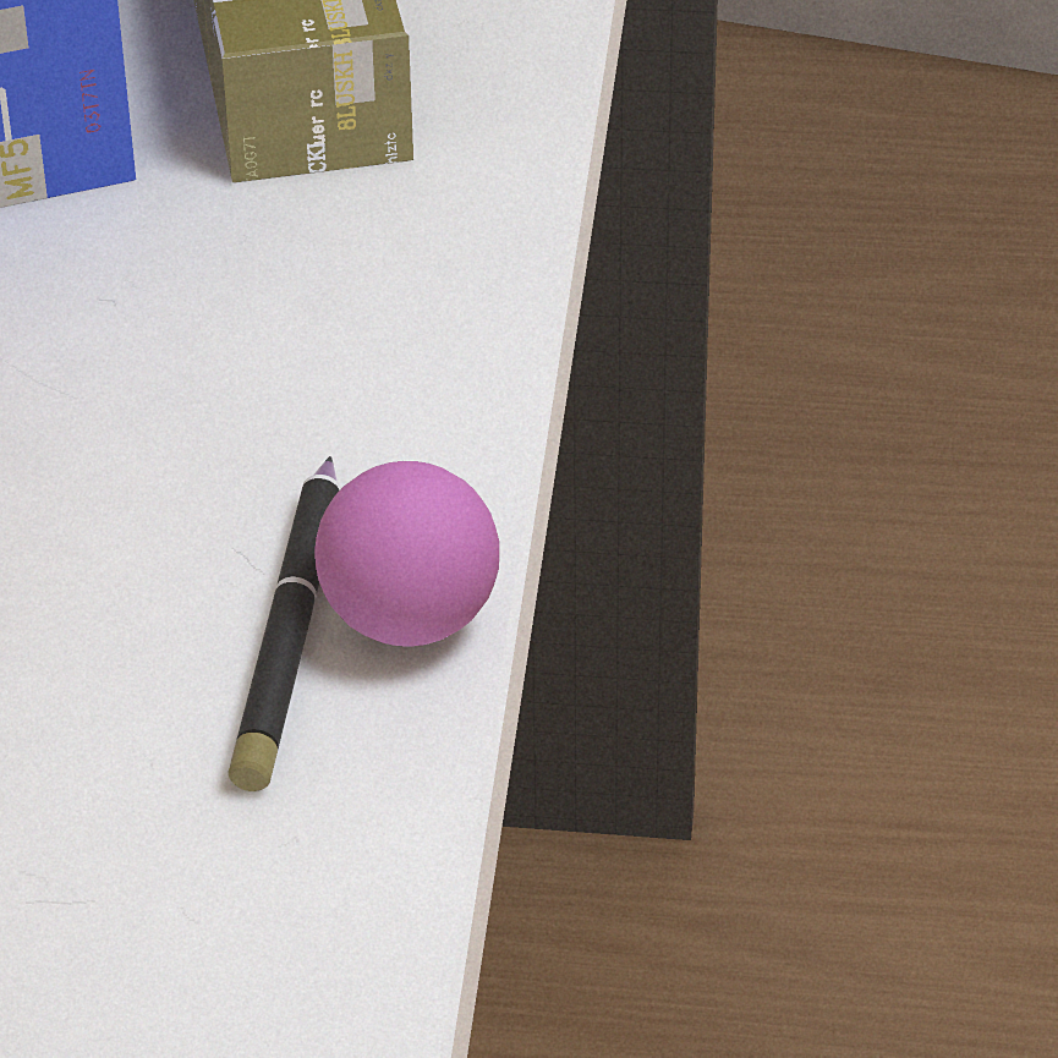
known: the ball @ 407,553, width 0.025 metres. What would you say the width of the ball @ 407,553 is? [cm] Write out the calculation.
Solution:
True size ≈ 2.5 cm (from the question)
There's nothing to calculate: the width is 2.5 cm.
